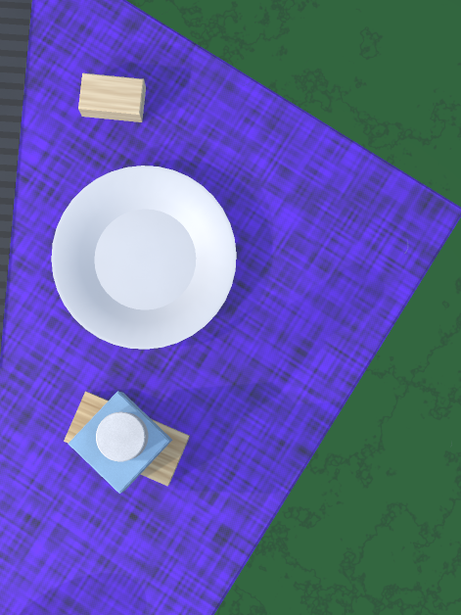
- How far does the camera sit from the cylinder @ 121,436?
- approximately 91.1 centimeters
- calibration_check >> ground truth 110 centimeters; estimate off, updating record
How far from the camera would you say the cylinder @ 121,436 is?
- 110 centimeters
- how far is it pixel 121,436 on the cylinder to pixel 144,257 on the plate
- approximately 21.8 centimeters
